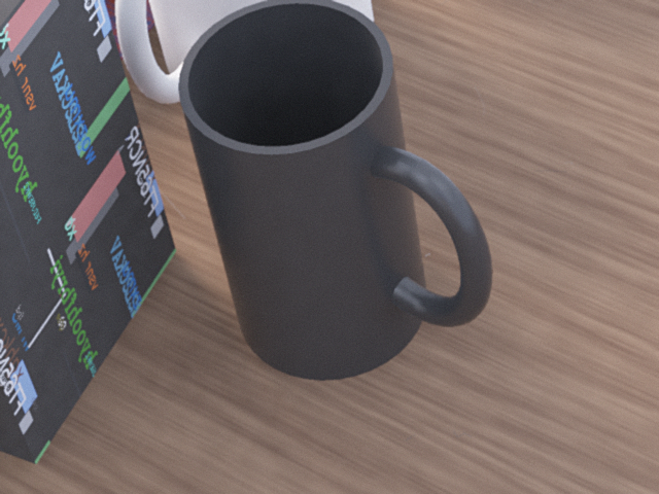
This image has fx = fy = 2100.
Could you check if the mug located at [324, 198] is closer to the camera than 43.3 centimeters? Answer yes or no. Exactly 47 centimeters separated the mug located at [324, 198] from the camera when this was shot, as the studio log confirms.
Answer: no
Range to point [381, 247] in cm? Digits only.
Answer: 49.3
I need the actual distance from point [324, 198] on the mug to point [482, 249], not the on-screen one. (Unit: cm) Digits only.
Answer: 3.7
